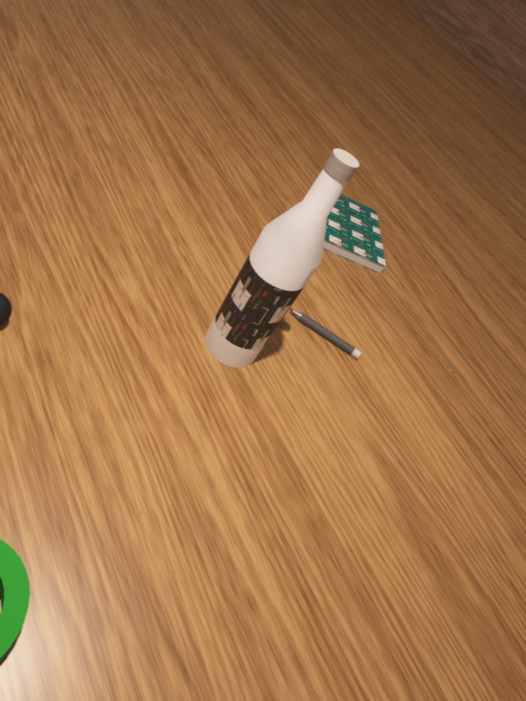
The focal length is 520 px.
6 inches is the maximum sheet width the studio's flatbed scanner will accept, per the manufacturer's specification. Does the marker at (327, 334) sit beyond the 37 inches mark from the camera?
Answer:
Nope
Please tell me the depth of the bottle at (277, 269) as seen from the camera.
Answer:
That's 22.4 inches.
